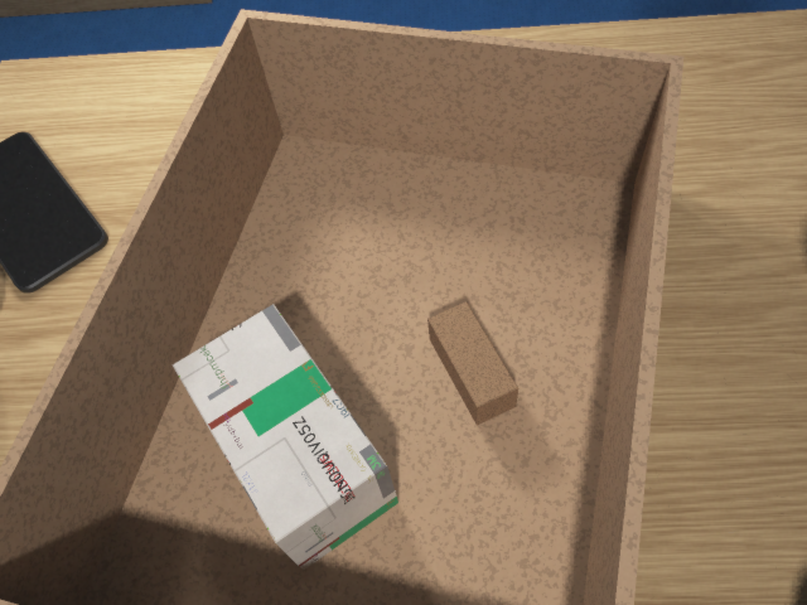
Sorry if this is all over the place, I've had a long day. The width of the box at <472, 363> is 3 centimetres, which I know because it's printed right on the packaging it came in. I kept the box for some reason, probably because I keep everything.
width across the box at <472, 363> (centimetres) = 3
